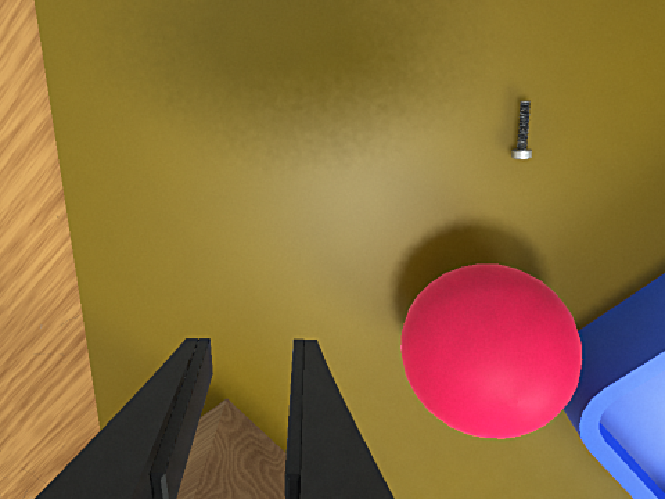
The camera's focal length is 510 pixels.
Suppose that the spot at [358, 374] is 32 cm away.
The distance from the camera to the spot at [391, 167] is 27 cm.
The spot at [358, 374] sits 32 cm from the camera.
